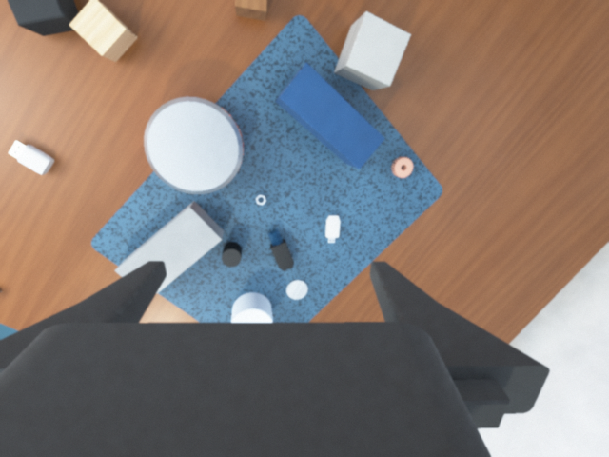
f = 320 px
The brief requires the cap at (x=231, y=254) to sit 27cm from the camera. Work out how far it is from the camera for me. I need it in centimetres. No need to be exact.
Around 33cm
